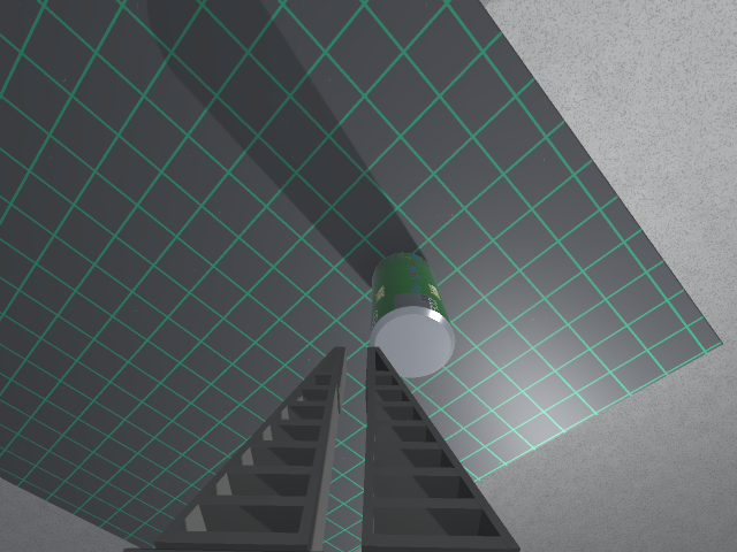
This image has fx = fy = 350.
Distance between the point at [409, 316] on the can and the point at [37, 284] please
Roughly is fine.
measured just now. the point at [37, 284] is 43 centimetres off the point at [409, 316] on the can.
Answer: 43 centimetres.
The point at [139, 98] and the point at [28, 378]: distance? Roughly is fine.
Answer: Roughly 40 centimetres.
